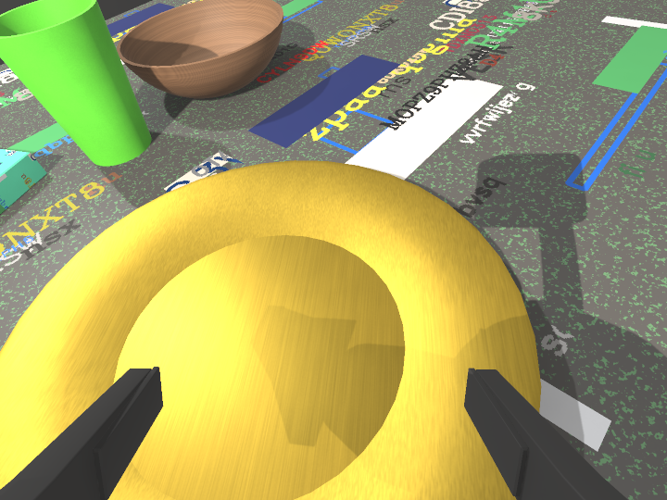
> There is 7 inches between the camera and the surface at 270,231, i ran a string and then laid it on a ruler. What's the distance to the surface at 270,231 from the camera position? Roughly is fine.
7 inches
